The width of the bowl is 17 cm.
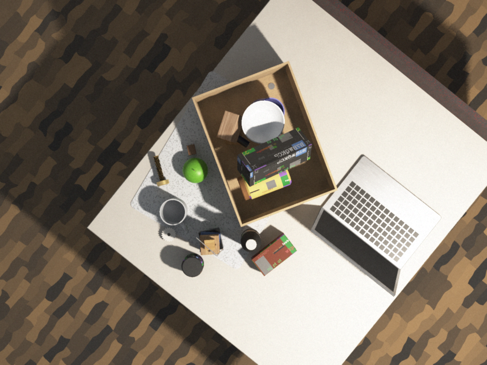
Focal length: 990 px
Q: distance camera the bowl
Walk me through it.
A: Physical span = 17.0 cm (as stated)
Endpoints: (243, 130), (282, 112)
Span in pixels = sqrt((282 - 243)^2 + (130 - 112)^2) = 43 px
Distance = focal length * physical span / span in pixels = 990 * 17.0 / 43 = 391.4 cm
